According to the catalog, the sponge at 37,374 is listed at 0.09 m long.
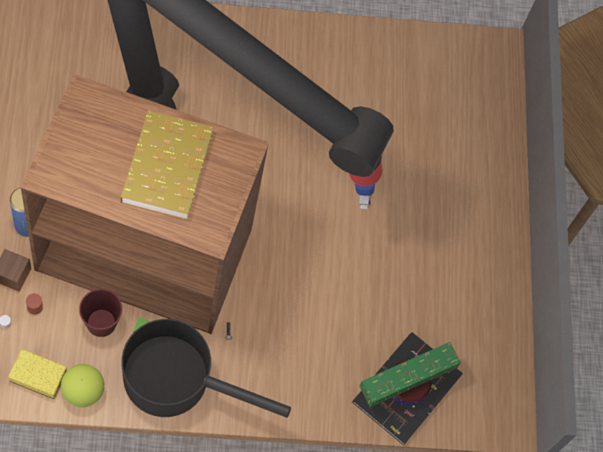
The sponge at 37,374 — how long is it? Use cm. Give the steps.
True size = 9.0 cm (given)
No estimate is needed, so the answer is 9.0 cm.
